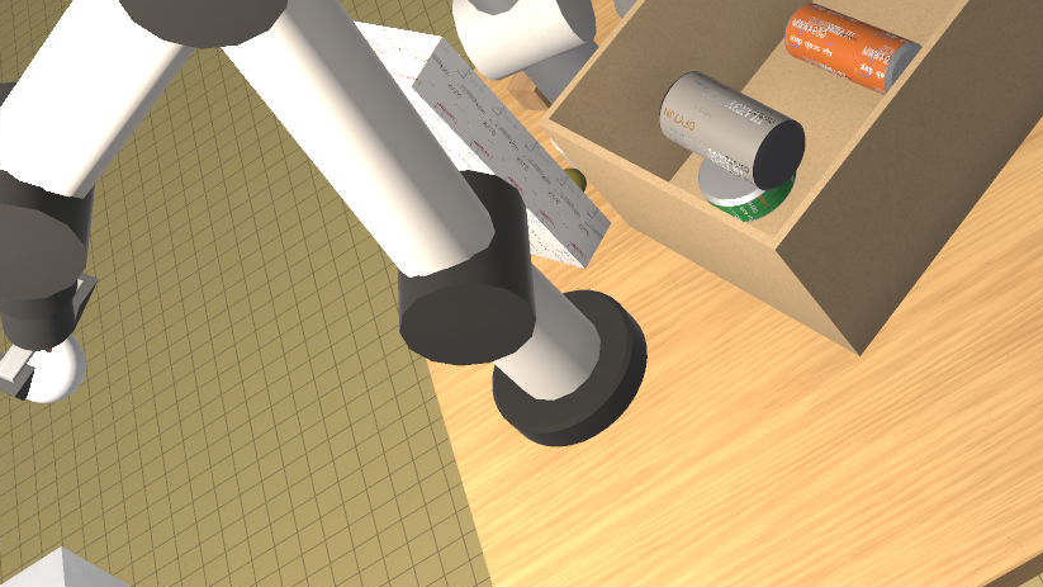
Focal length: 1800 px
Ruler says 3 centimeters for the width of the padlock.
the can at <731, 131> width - 6 centimeters
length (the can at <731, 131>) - 13 centimeters
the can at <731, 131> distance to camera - 154 centimeters
